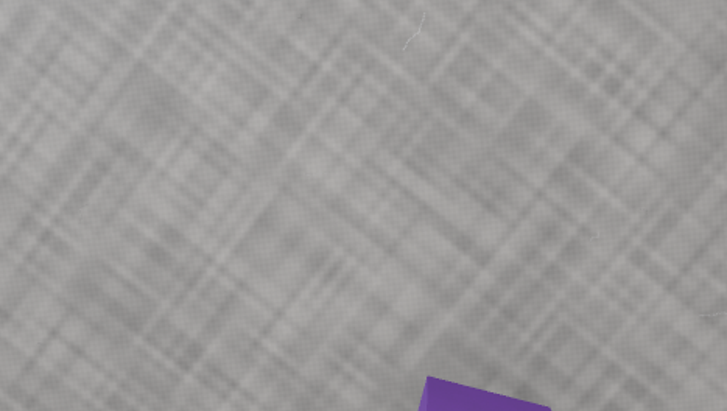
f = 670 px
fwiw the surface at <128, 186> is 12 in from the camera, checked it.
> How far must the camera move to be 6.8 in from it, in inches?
5.2 in
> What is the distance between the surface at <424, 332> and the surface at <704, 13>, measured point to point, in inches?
7.2 in
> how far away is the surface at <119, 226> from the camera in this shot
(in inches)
12.1 in
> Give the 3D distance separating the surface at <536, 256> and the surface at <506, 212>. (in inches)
0.9 in
